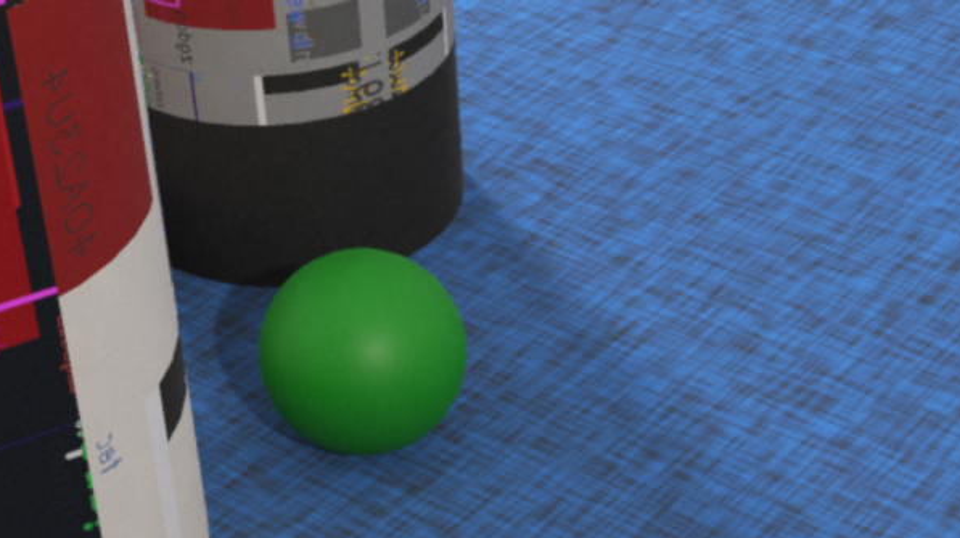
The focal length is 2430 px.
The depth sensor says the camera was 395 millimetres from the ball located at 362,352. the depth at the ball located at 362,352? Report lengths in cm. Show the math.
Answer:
Distance = 39.5 cm (your figure)
Answer: 39.5 cm
